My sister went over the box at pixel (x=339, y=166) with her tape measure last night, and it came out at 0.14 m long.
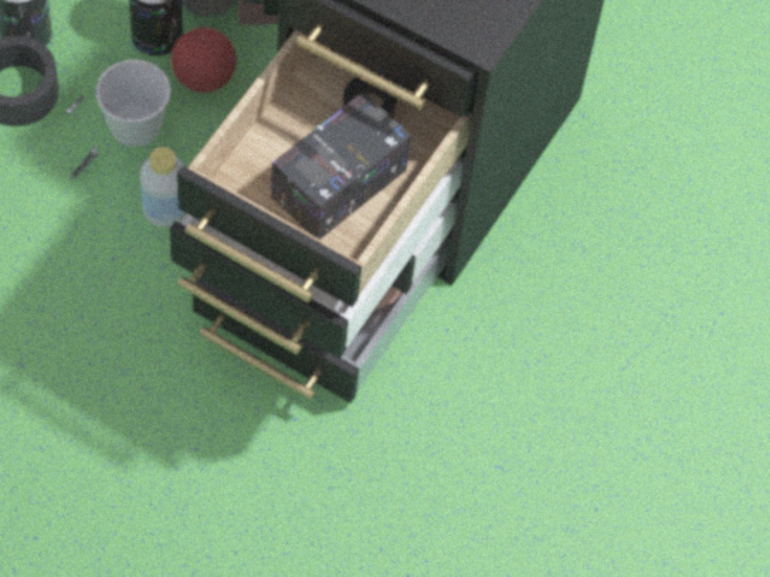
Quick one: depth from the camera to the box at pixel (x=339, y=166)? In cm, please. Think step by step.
True size = 14.0 cm (given)
Opposite edges: (285, 209), (394, 122)
Apparent size = sqrt((394 - 285)^2 + (209 - 122)^2) = 139 px
Focal length: about 2200 px
Depth = focal length * true size / apparent size = 2200 * 14.0 / 139 = 221.6 cm
